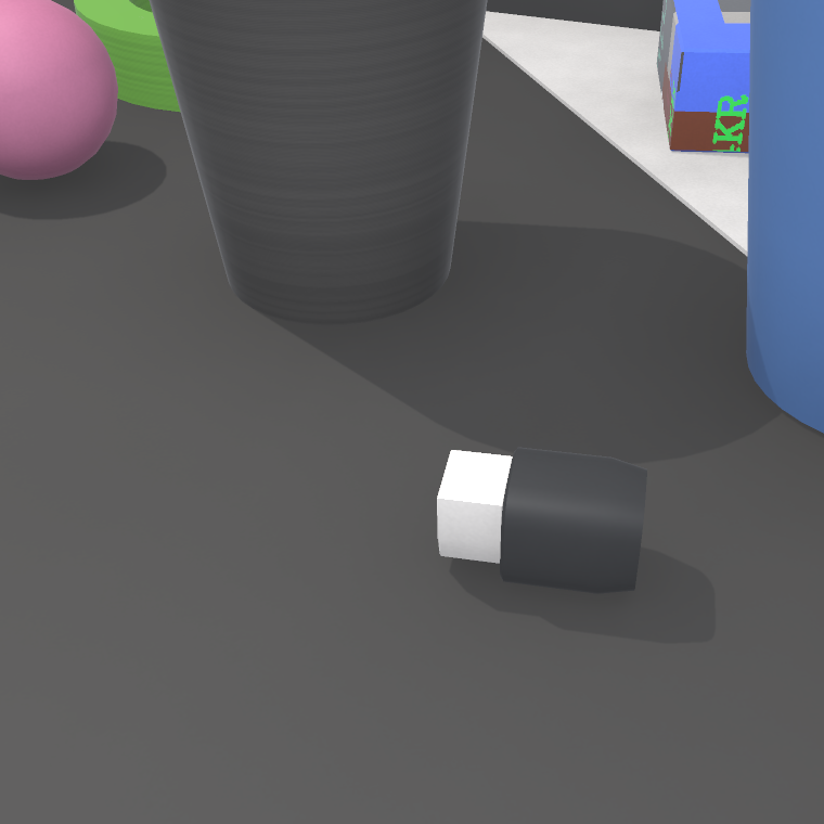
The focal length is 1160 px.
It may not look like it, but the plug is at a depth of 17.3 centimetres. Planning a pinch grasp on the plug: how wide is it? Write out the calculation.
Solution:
Depth = 17.3 cm (from the question)
Edge pixels: (532, 585), (547, 450)
Size in pixels = sqrt((547 - 532)^2 + (585 - 450)^2) = 136 px
Real size = depth * size in pixels / focal length = 17.3 * 136 / 1160 = 2.0 cm
